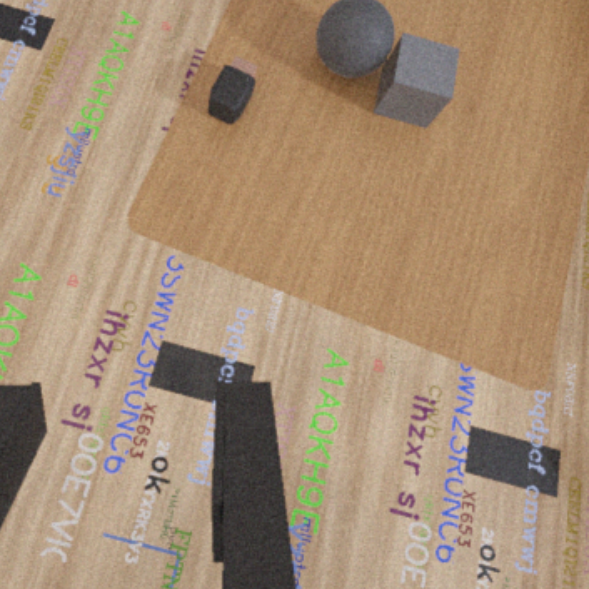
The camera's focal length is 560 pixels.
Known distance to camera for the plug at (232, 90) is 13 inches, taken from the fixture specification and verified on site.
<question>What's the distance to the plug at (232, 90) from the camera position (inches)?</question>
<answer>13</answer>
